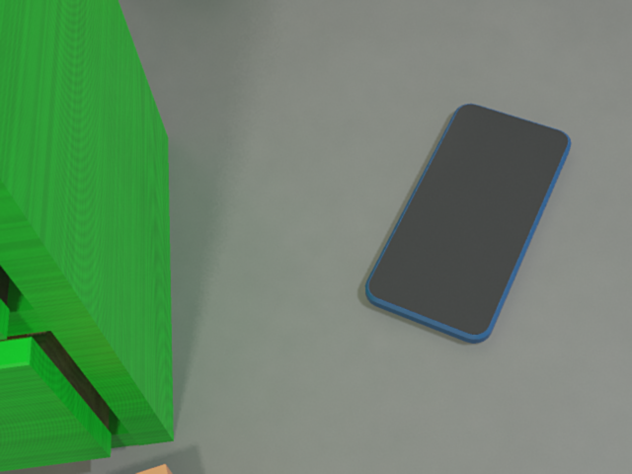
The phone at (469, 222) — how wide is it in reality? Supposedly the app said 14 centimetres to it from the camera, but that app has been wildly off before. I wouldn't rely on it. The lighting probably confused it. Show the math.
Depth ≈ 50.4 cm
Opposite edges: (412, 194), (528, 244)
Apparent size = sqrt((528 - 412)^2 + (244 - 194)^2) = 126 px
Focal length ≈ 890 px
Physical size = depth * apparent size / focal length = 50.4 * 126 / 890 = 7.1 cm
